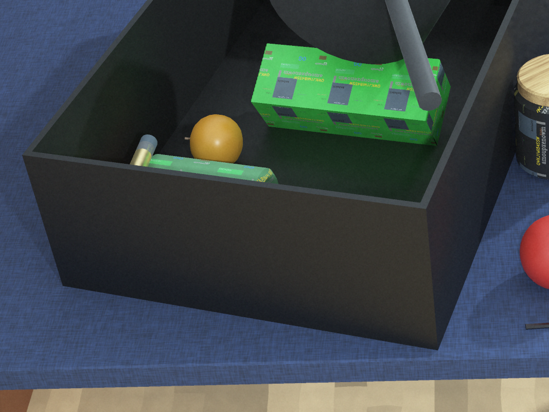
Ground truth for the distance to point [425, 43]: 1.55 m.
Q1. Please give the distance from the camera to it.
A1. 1.55 m

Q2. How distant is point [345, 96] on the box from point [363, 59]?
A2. 0.05 m

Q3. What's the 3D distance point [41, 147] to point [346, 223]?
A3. 0.3 m

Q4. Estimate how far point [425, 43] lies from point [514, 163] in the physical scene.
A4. 0.24 m

